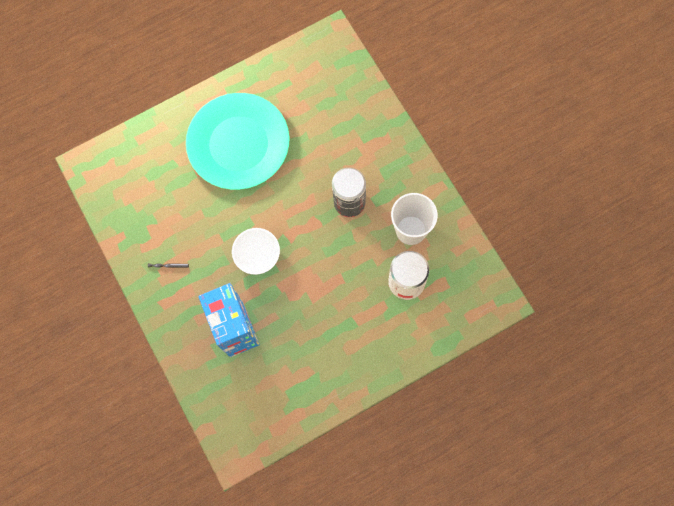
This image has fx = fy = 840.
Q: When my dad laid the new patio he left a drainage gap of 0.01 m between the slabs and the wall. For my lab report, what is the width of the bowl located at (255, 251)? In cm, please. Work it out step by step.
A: Depth ≈ 170.3 cm
Endpoints: (239, 267), (272, 234)
Apparent span = sqrt((272 - 239)^2 + (267 - 234)^2) = 47 px
Real span = depth * apparent span / focal length = 170.3 * 47 / 840 = 9.5 cm
